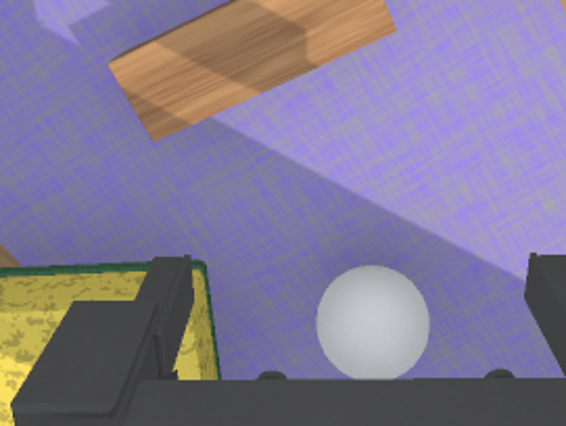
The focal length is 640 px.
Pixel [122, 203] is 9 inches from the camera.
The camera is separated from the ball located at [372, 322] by 8 inches.
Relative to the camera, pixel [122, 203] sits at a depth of 9 inches.
